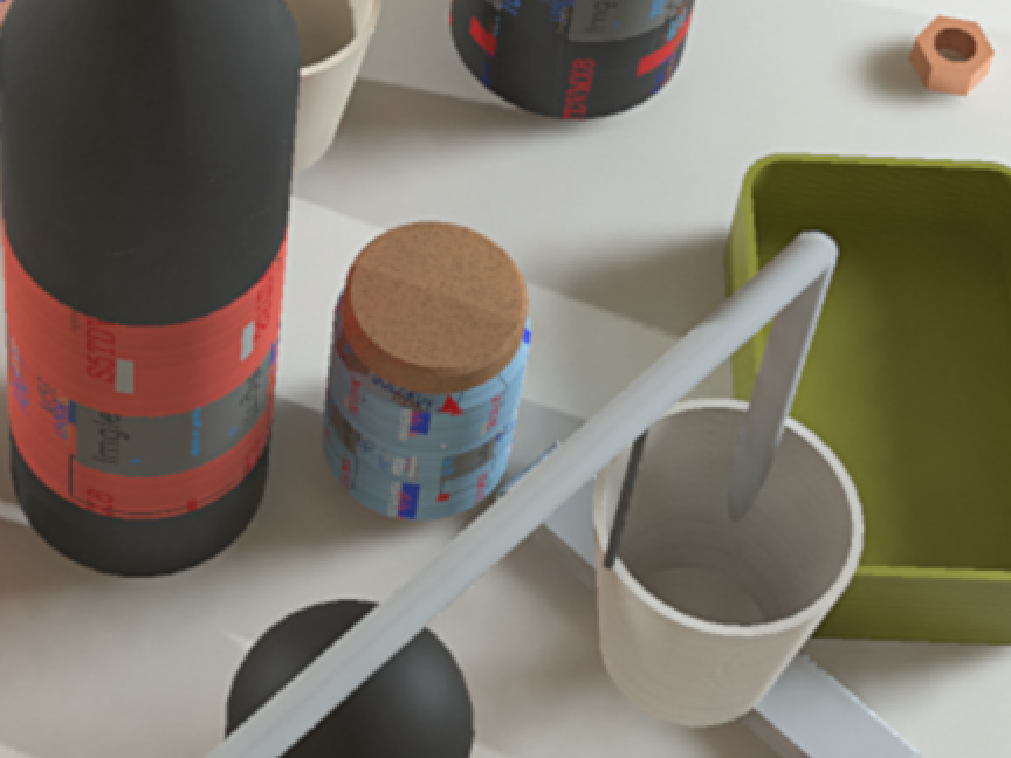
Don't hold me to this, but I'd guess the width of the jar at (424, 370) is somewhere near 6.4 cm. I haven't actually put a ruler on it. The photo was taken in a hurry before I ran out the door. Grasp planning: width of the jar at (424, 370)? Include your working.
Depth ≈ 110.8 cm
Endpoints: (330, 358), (521, 382)
Size in pixels = √((521 - 330)² + (382 - 358)²) = 193 px
Focal length ≈ 3420 px
Physical size = depth × size in pixels / focal length = 110.8 × 193 / 3420 = 6.3 cm
